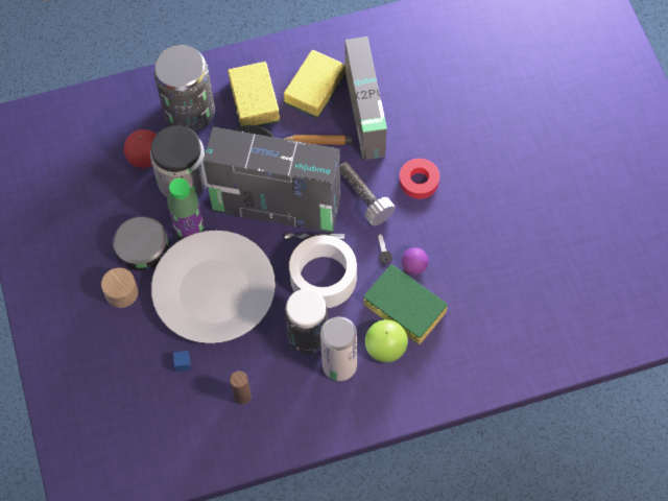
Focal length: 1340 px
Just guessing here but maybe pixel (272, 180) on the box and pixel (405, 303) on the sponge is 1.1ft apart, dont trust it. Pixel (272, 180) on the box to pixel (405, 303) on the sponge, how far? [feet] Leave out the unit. 0.9
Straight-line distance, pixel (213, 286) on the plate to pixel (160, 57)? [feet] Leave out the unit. 1.2
